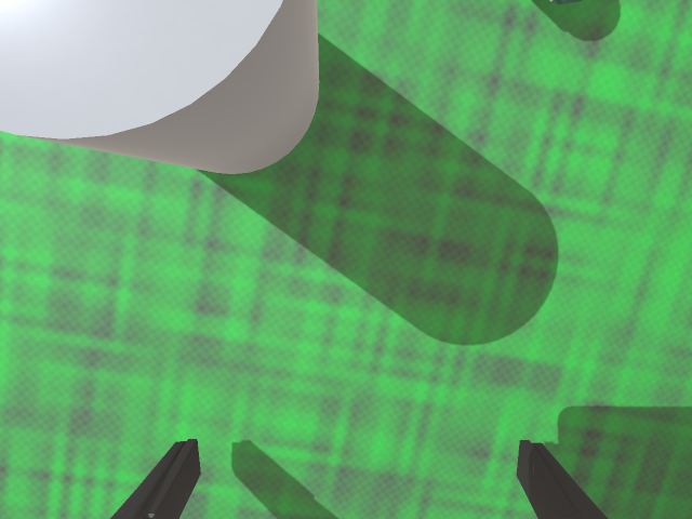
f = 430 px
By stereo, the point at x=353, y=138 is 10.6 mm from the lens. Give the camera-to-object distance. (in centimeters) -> I think there's been a mix-up: it looks like 10.6 centimetres, not 10.6 mm.
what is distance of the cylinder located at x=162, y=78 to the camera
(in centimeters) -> 3.6 centimetres
